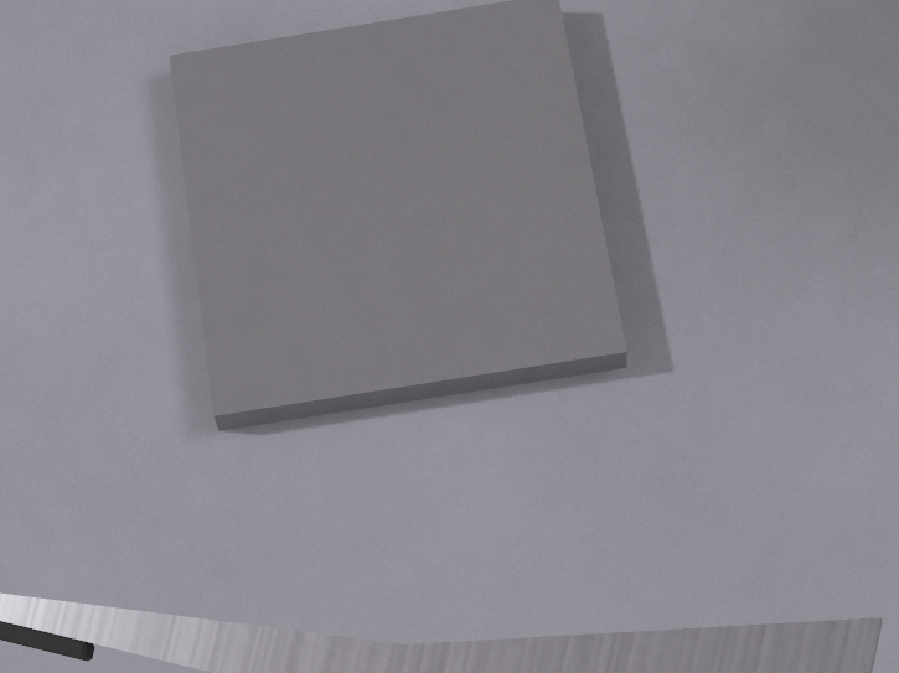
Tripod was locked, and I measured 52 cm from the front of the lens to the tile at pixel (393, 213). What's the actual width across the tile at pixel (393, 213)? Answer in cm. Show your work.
Distance from the camera = 52.0 cm (given)
Opposite edges: (193, 242), (593, 180)
Size in the image = √((593 - 193)² + (242 - 180)²) = 405 px
Focal length ≈ 2860 px
Real size = distance from the camera · size in the image / focal length = 52.0 · 405 / 2860 = 7.4 cm
